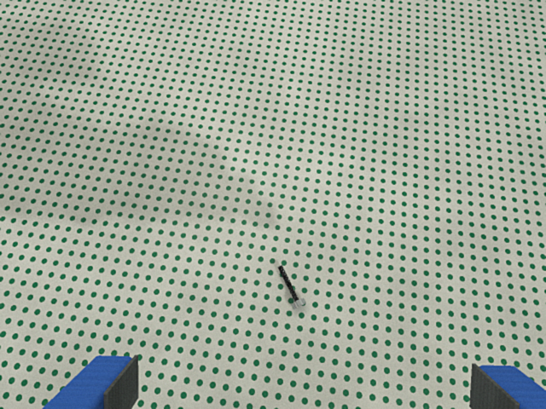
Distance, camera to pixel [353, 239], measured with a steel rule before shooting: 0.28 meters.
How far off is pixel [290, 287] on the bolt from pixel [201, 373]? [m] 0.087 meters.
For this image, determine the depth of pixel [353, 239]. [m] 0.28 meters.
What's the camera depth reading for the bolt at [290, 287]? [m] 0.259 meters.
